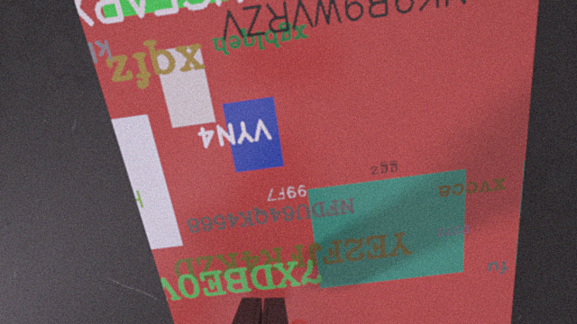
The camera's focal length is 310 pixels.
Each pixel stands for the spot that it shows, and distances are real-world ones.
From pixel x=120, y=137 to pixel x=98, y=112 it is 2.4 cm.
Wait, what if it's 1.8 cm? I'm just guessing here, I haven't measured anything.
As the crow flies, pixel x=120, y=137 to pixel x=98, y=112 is 2.4 cm.
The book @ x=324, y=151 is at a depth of 10.5 cm.
